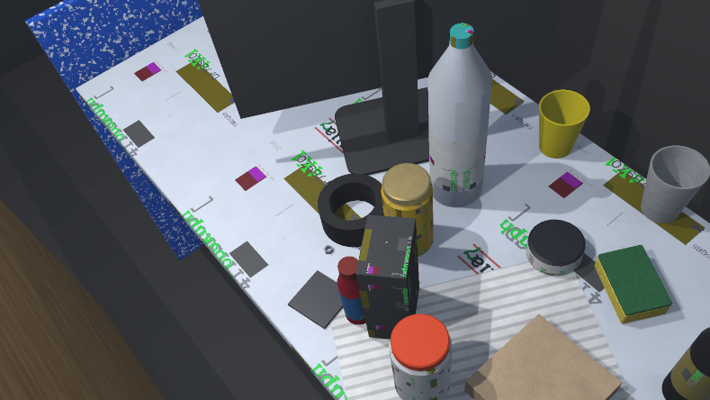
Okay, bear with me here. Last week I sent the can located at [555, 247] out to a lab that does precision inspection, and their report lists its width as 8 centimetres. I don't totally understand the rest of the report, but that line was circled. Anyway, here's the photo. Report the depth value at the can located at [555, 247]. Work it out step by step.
True span = 8.0 cm (given)
Endpoints: (527, 240), (582, 254)
Apparent span = sqrt((582 - 527)^2 + (254 - 240)^2) = 57 px
Focal length: about 640 px
Depth = focal length * true span / apparent span = 640 * 8.0 / 57 = 89.8 cm
